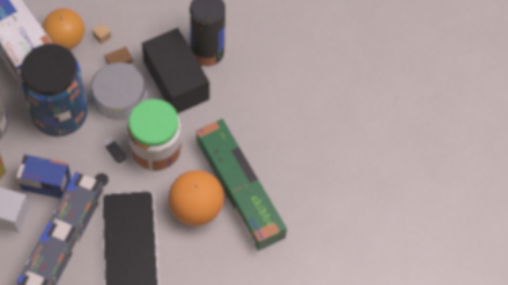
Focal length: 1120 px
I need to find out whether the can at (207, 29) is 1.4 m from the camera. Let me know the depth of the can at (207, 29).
About 1.64 m from the camera.
